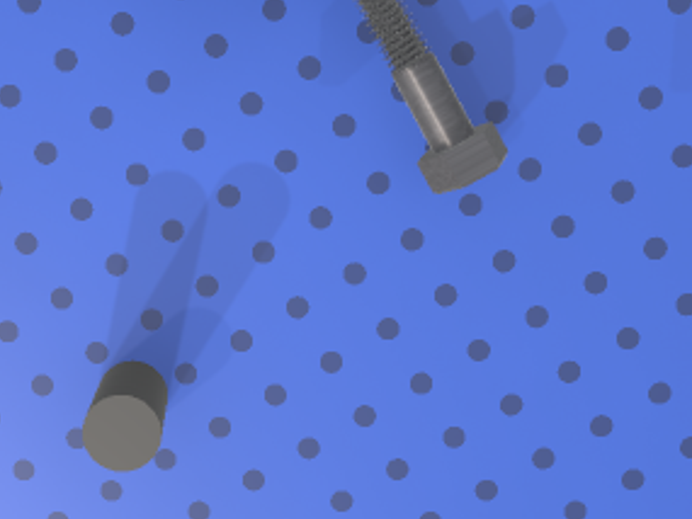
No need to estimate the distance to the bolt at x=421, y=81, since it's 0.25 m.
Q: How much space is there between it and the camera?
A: The camera is 0.25 m from the bolt at x=421, y=81.
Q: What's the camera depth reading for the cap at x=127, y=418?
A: Depth: 0.237 m.
